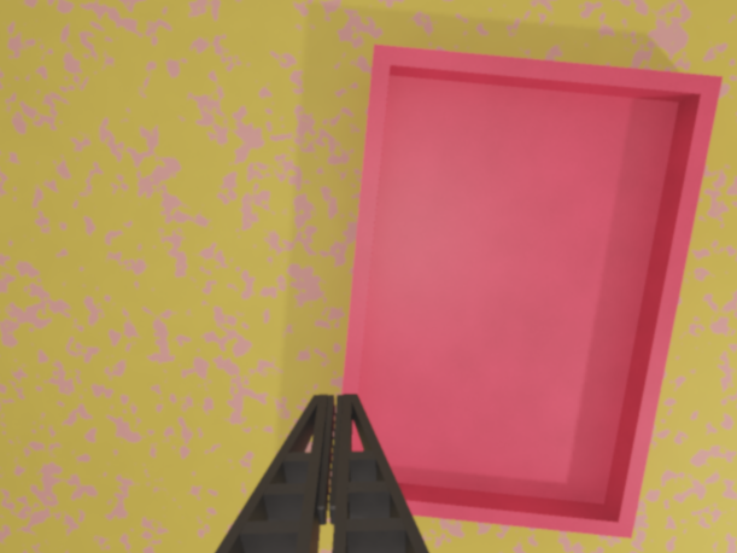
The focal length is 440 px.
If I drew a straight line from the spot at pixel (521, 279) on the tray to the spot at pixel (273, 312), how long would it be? I'd say 114 mm.
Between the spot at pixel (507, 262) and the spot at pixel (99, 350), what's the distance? About 195 mm, straight-line.
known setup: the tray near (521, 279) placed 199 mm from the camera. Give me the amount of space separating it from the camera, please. The camera is 199 mm from the tray near (521, 279).
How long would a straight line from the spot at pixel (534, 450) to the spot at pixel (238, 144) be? I get 197 mm.
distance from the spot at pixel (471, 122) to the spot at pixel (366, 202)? 58 mm
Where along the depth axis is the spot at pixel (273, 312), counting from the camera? That's 206 mm.
